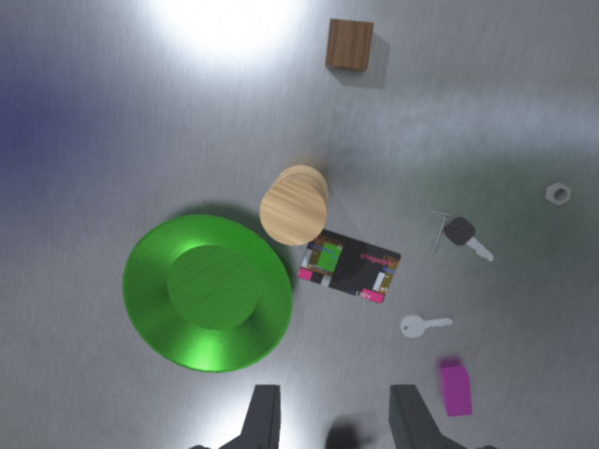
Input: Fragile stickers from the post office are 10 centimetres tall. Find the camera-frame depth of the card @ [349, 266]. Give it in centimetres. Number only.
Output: 40.3
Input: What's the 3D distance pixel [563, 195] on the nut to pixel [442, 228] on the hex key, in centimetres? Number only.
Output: 10.4
